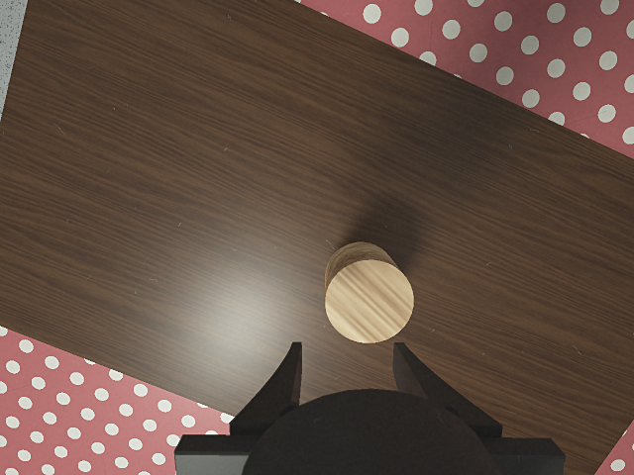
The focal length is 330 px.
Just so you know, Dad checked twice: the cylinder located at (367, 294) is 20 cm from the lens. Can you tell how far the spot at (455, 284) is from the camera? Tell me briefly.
That's 25.2 cm.

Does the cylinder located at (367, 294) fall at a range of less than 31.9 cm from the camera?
yes

